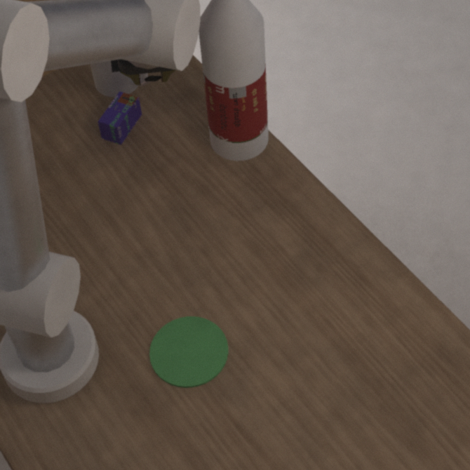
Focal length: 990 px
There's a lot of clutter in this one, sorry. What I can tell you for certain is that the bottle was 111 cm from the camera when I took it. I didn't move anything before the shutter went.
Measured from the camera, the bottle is 111 cm away.
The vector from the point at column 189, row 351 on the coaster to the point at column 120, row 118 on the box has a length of 33 cm.
